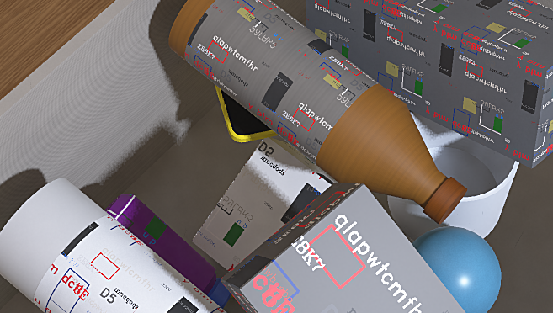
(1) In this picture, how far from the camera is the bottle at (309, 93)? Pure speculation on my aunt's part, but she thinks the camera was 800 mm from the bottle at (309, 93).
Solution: Its depth is about 843 mm.
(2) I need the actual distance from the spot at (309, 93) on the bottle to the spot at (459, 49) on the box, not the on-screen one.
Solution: approx 101 mm
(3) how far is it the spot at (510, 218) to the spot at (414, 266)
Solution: It comes to 279 mm.
